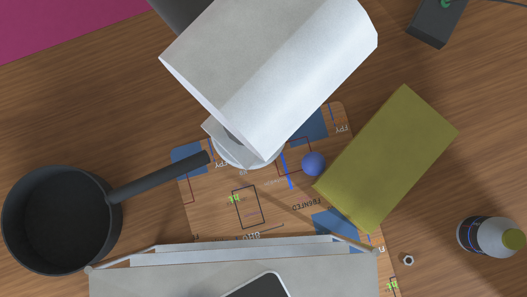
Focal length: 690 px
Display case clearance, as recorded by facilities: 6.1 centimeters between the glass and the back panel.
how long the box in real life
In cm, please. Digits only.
21.9
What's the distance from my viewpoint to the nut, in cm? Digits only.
113.2
